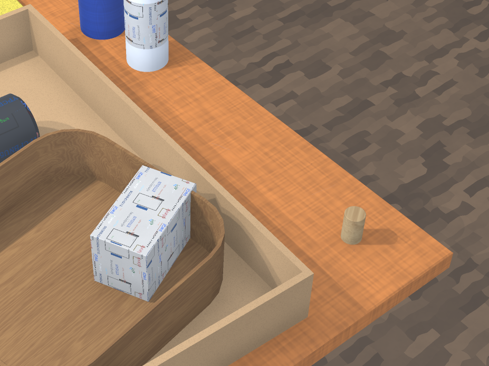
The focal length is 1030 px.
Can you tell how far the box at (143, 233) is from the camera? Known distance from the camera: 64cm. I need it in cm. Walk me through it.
Depth = 64.0 cm (as stated)
So the depth is 64.0 cm.
